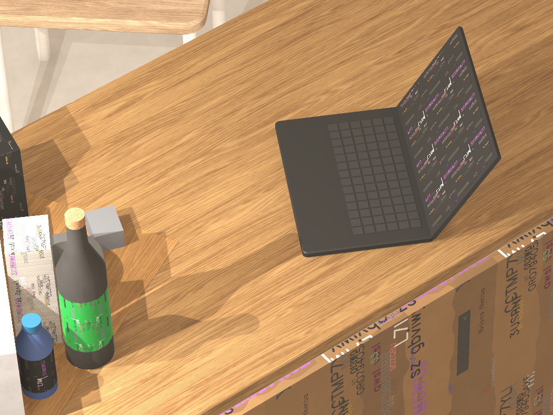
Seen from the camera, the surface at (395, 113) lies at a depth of 15 feet.
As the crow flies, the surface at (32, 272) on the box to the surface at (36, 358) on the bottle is 0.4 feet.
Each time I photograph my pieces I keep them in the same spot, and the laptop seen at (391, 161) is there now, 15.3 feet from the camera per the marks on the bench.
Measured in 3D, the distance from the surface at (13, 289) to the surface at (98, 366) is 0.6 feet.
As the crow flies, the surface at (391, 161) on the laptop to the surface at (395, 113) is 0.4 feet.
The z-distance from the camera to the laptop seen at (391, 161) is 15.3 feet.
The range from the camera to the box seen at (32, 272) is 14 feet.
